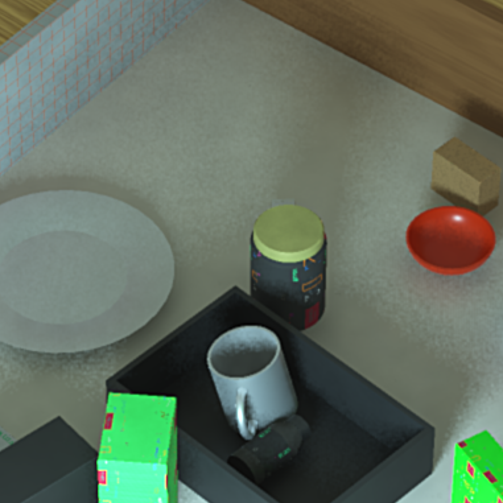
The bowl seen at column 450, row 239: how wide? 0.1 m
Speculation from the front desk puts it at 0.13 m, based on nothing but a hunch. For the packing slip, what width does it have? 0.1 m
